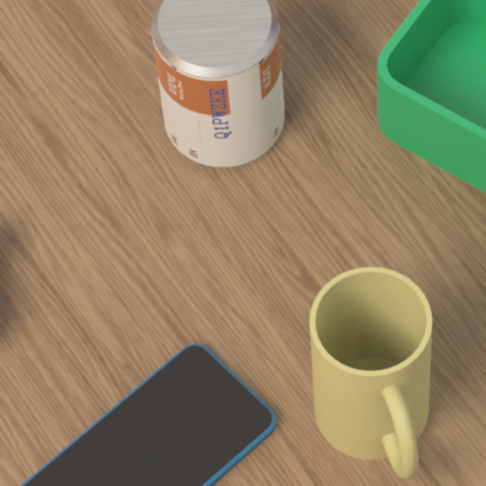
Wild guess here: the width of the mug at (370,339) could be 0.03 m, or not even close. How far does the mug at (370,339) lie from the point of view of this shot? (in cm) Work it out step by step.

Physical size ≈ 6.5 cm
Edge pixels: (312, 370), (429, 374)
Size in pixels = sqrt((429 - 312)^2 + (374 - 370)^2) = 117 px
Focal length ≈ 2550 px
Distance = focal length * physical size / size in pixels = 2550 * 6.5 / 117 = 141.7 cm
